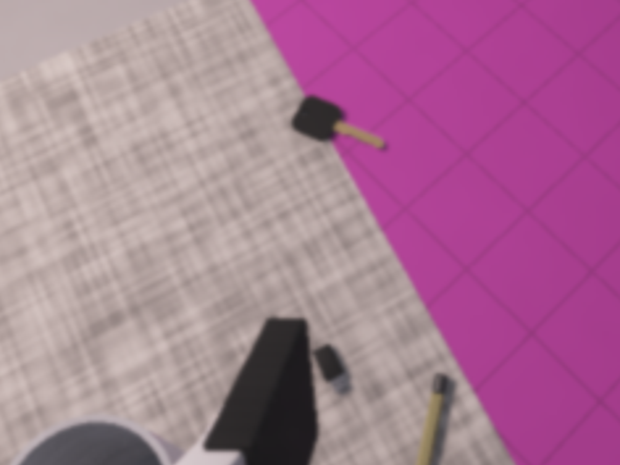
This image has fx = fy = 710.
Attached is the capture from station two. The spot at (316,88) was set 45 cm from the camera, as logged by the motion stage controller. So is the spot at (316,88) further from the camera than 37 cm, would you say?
yes

